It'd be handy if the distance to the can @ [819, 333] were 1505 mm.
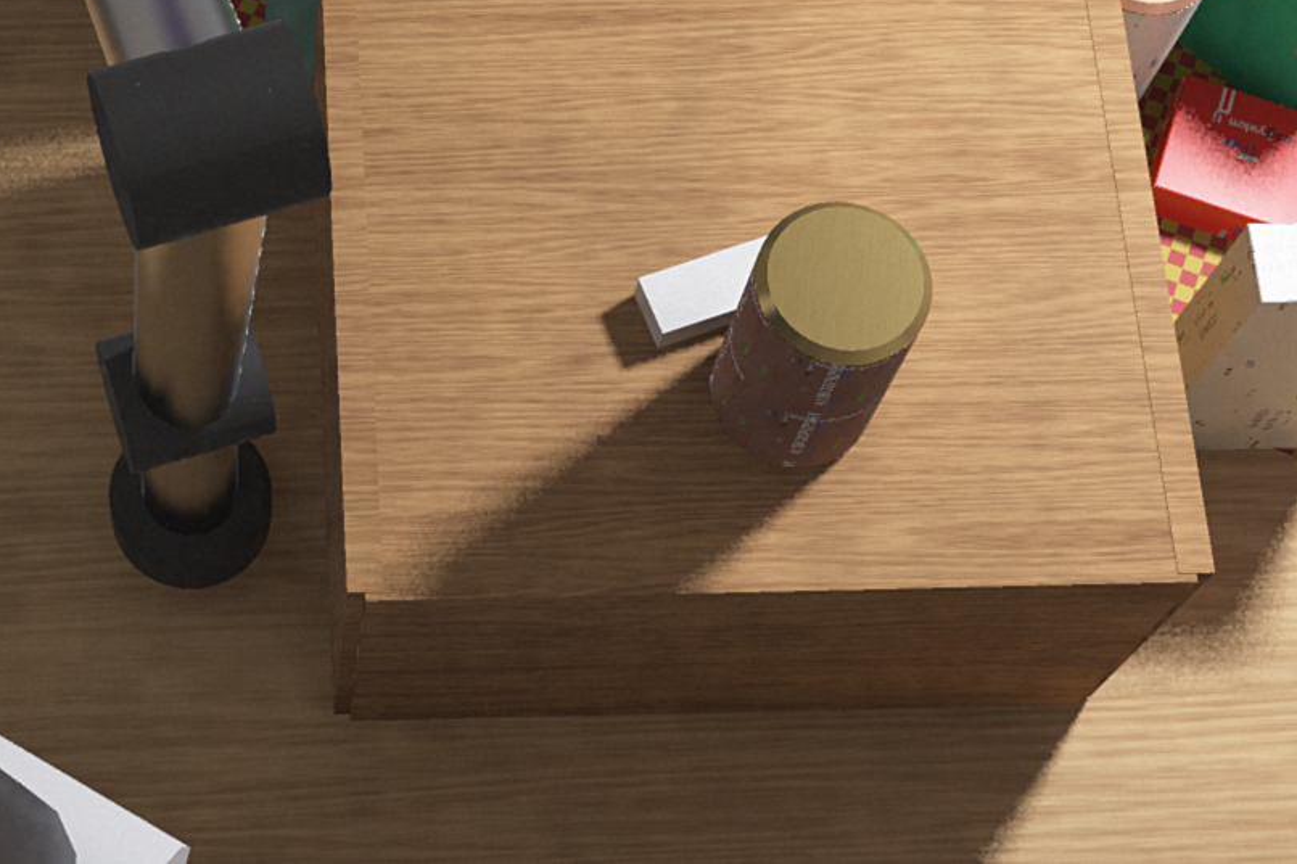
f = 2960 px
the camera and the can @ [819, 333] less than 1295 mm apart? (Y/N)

Y

